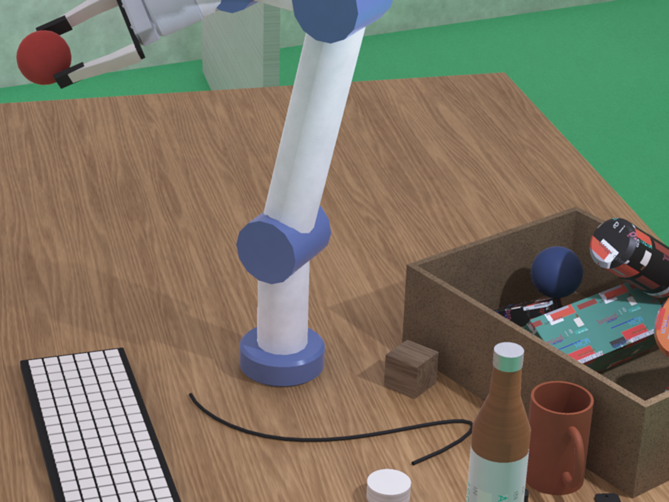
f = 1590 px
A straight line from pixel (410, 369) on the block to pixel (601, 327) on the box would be 0.24 m long.
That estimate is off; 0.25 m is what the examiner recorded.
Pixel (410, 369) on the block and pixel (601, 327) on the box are 0.25 m apart.
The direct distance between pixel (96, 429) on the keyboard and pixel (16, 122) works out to 1 m.
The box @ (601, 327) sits 2.02 m from the camera.
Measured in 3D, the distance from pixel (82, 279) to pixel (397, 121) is 0.78 m.
